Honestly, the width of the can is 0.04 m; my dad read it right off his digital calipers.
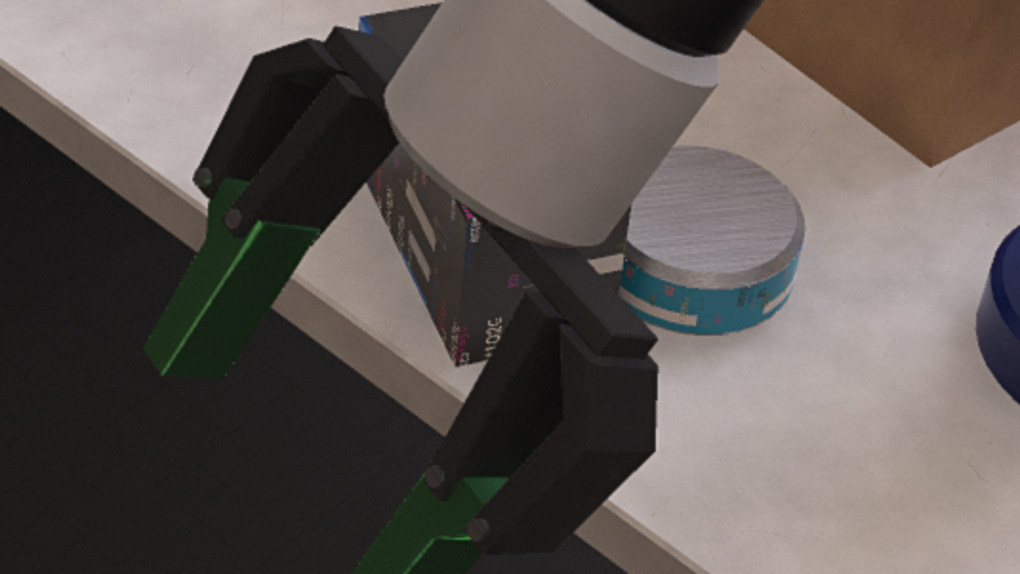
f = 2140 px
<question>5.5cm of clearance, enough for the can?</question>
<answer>Yes</answer>
